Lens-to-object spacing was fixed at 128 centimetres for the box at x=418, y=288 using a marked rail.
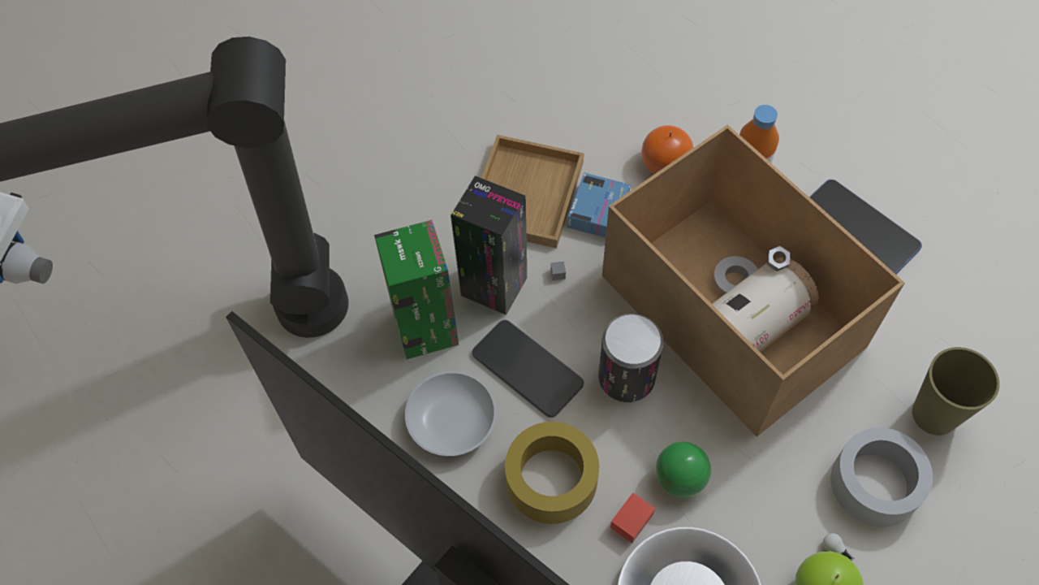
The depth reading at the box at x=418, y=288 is 128 centimetres.
